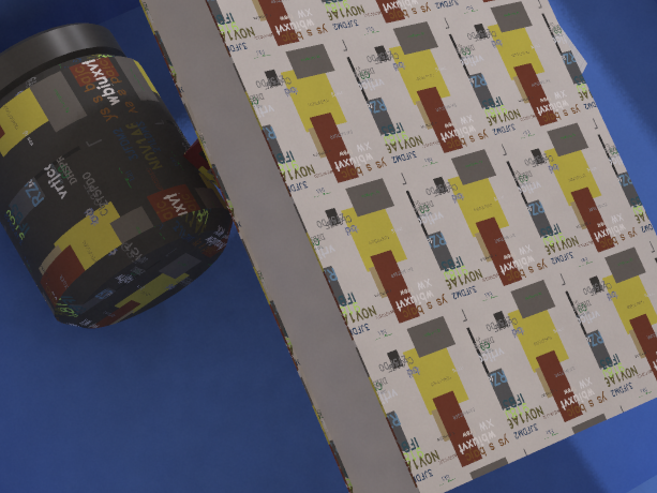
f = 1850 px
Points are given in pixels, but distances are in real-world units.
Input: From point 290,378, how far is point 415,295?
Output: roughly 125 mm
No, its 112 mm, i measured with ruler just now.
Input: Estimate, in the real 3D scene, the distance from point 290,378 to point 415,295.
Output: 112 mm
